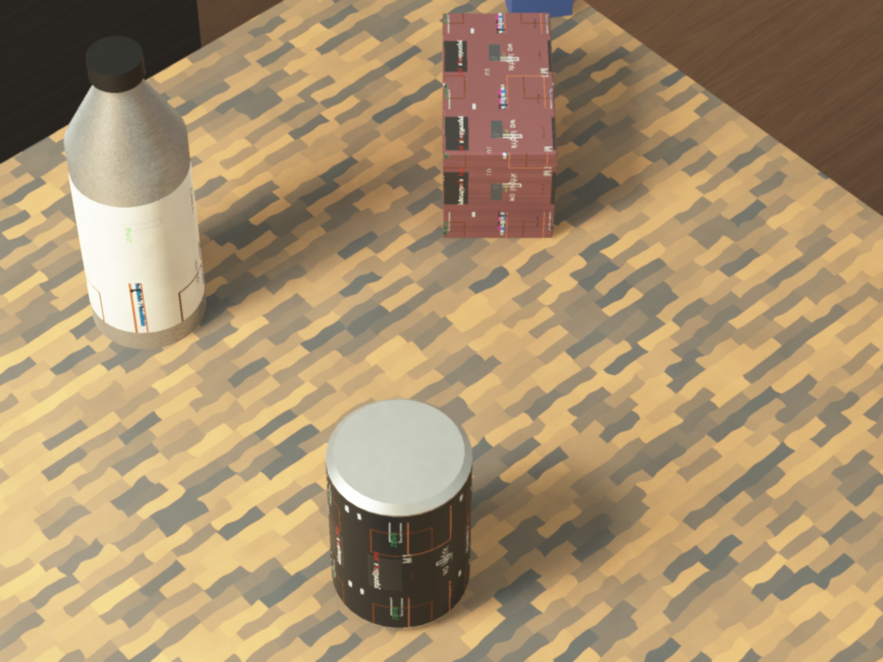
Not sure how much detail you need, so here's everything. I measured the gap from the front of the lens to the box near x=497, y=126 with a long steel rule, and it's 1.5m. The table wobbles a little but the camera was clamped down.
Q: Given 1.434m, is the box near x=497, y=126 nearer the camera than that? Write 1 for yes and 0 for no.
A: 0
